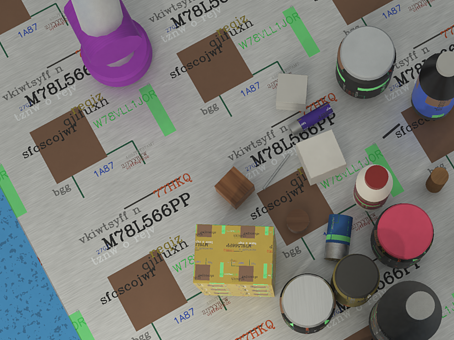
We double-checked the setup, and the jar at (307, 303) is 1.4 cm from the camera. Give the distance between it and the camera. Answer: 1.4 cm can't be right. It looks like about 1.4 m.
